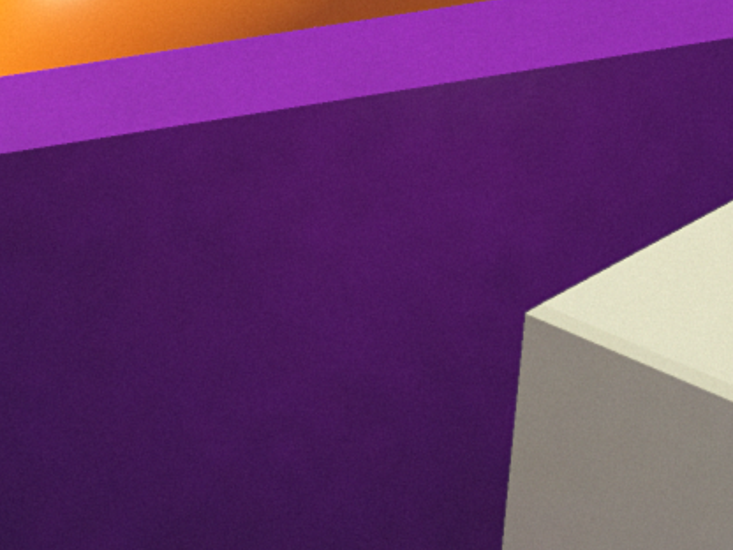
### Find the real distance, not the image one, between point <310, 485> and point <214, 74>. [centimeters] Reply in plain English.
About 5.6 centimeters, straight-line.

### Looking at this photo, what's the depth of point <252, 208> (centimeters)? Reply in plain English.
Depth: 41.8 centimeters.

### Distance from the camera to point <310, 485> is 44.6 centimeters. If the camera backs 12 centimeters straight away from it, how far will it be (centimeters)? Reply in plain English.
That would be 56.6 centimeters.

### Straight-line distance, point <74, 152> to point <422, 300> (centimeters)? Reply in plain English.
Straight line: 4.7 centimeters.

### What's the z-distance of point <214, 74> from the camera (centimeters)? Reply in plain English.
41.5 centimeters.

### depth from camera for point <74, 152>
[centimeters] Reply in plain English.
That's 40.8 centimeters.

